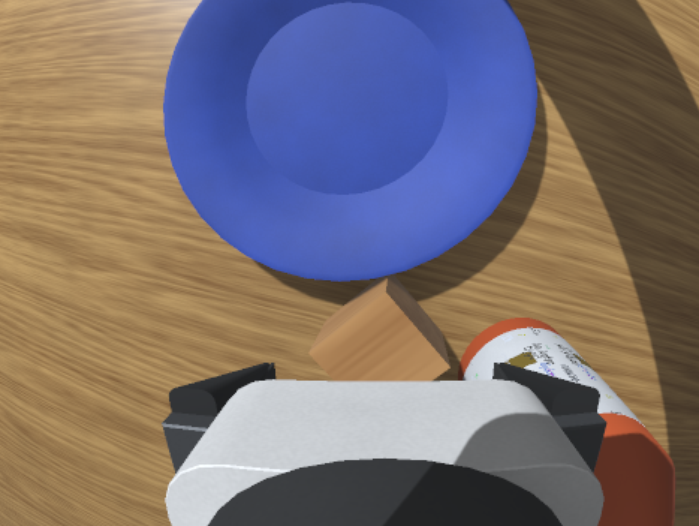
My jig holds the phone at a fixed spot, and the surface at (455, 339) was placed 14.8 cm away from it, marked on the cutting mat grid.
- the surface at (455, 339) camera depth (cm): 14.8
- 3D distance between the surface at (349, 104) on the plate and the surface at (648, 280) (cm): 13.5
